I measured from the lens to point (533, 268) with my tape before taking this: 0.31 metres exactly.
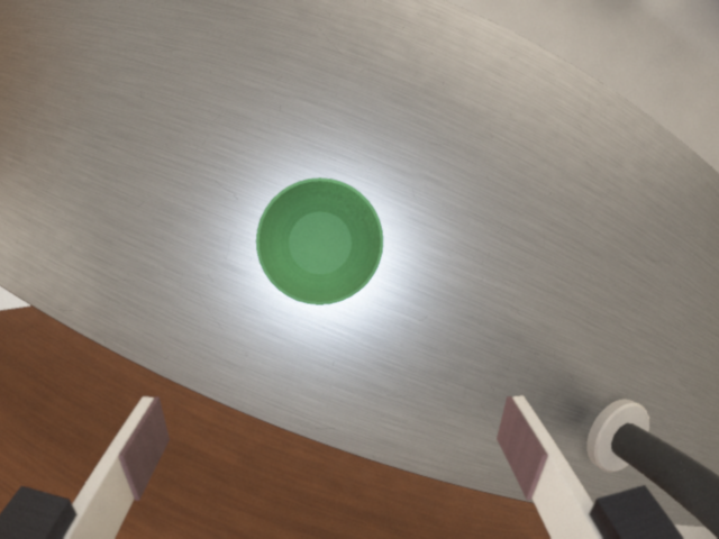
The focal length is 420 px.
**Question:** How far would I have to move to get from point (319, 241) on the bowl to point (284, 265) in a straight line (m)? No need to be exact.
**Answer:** Around 0.03 metres.

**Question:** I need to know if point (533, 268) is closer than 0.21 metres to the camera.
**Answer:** No.

